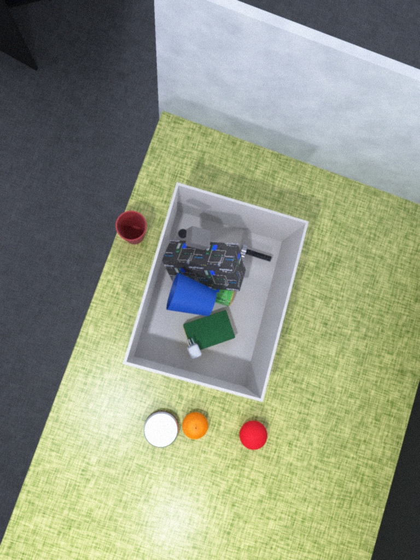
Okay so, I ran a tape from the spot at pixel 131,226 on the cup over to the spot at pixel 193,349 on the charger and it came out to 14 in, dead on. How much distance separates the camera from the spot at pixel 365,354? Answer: 48 in from the camera.
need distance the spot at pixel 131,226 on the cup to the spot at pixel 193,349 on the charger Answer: From what you told me, 14 in.
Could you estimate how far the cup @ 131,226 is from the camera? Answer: The camera is 47 in from the cup @ 131,226.
